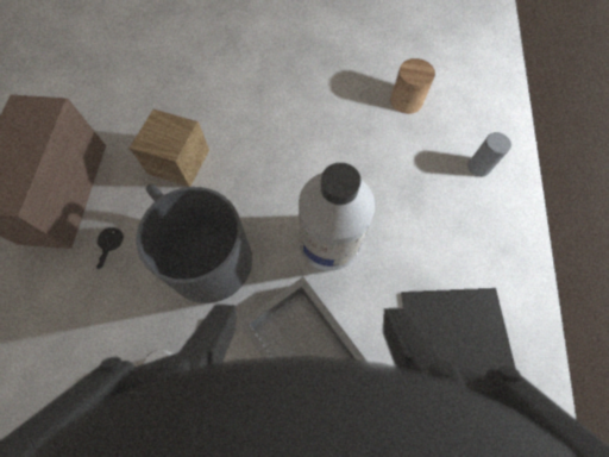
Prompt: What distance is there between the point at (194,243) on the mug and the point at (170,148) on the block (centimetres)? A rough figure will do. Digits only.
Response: 10

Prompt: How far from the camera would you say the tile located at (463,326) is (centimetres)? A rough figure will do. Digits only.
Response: 36

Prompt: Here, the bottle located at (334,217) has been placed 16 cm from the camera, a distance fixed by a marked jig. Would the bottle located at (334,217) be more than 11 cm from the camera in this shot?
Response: yes

